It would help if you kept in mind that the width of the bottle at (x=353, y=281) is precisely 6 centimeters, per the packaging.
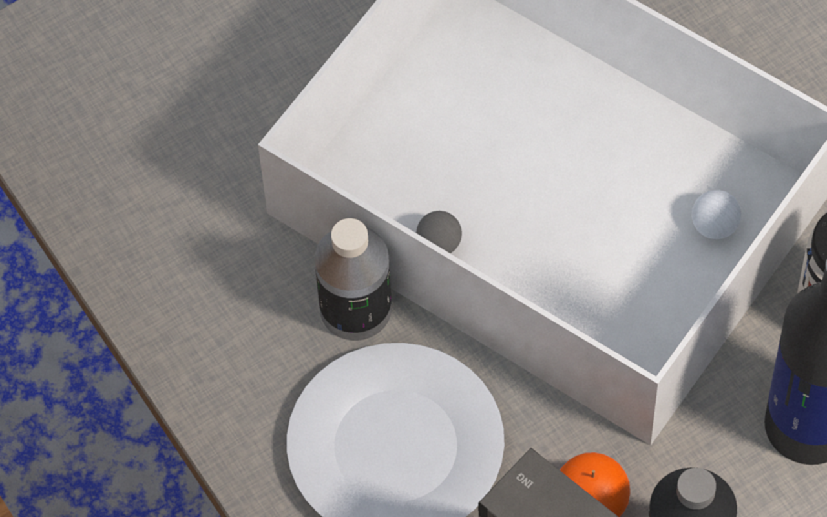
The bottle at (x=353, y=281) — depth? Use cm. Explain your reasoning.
Actual size = 6.0 cm (given)
Opposite edges: (316, 282), (389, 276)
Apparent size = sqrt((389 - 316)**2 + (282 - 276)**2) = 73 px
Focal length ~ 2960 px
Depth = focal length * actual size / apparent size = 2960 * 6.0 / 73 = 243.3 cm
